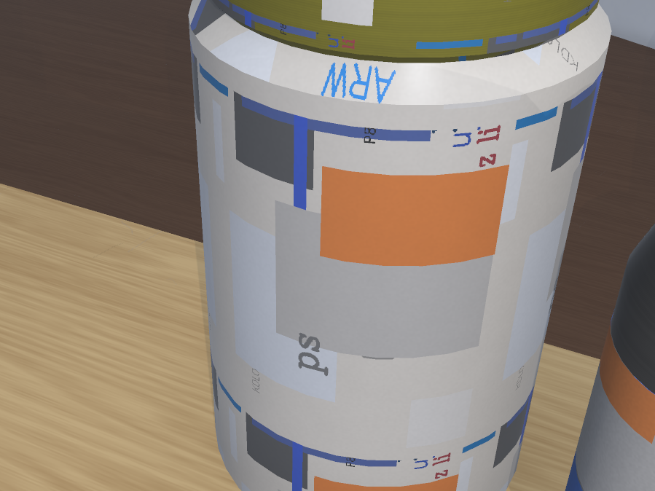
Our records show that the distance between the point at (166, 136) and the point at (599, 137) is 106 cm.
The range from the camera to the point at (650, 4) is 268 cm.
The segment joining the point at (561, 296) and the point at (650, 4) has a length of 128 cm.
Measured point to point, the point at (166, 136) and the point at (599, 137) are 106 cm apart.
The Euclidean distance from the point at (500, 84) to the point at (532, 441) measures 15 cm.
